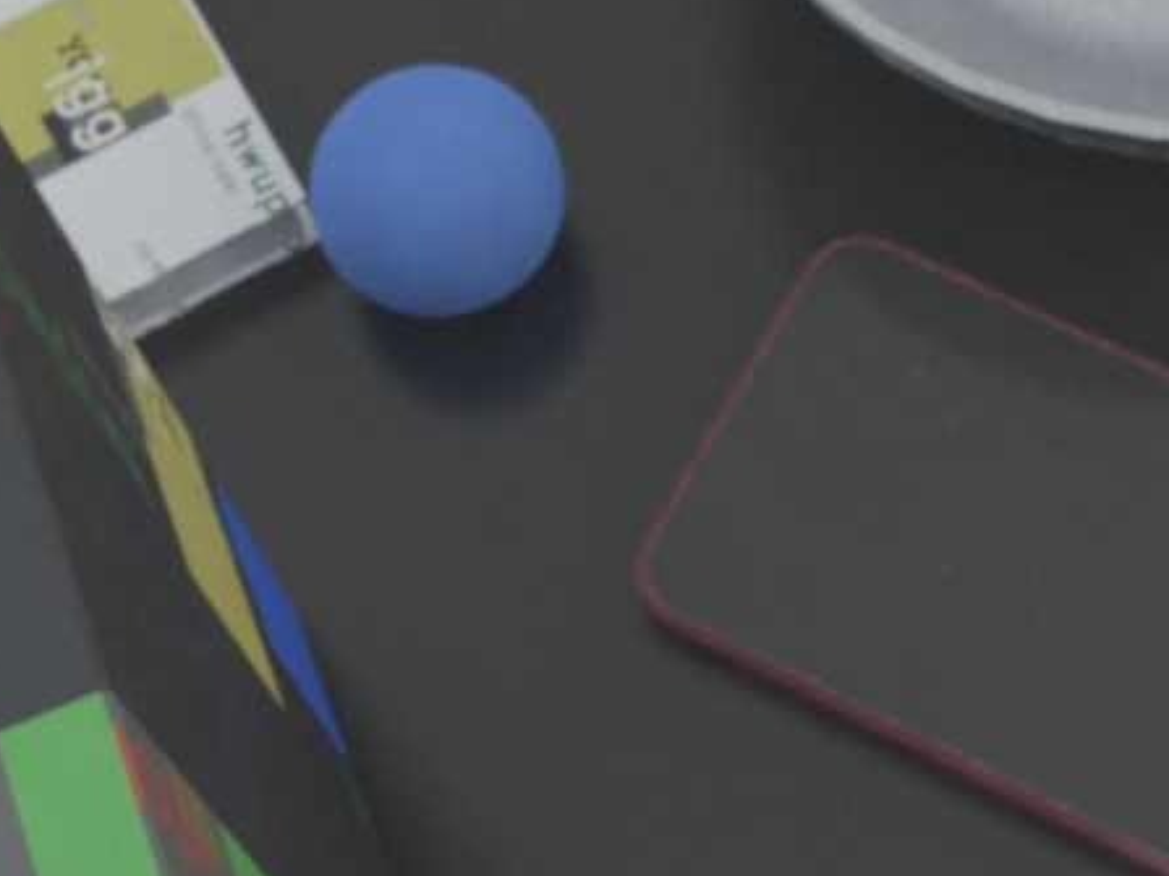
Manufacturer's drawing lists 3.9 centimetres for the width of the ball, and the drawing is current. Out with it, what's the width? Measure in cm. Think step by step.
Real size ≈ 3.9 cm (as stated)
There's nothing to calculate: the width is 3.9 cm.
